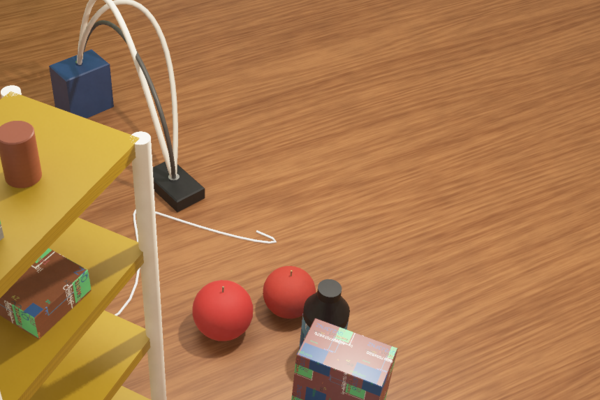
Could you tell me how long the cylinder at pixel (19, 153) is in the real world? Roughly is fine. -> 6 centimetres
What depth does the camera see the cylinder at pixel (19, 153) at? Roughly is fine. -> 71 centimetres
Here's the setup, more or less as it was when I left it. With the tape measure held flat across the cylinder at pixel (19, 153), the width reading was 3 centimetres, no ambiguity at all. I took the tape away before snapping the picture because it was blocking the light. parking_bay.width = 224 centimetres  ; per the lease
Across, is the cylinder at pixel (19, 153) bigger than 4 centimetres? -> no
